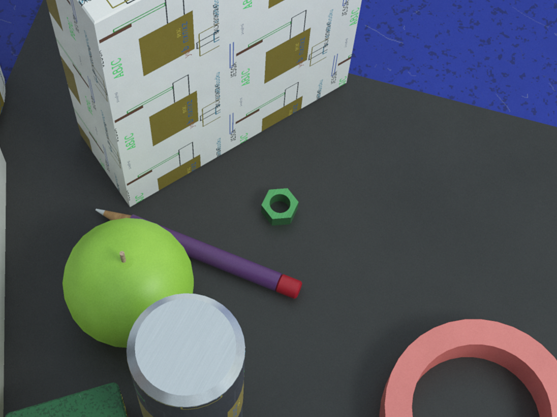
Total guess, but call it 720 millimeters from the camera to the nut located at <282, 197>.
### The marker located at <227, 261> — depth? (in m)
0.645

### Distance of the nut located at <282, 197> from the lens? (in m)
0.669

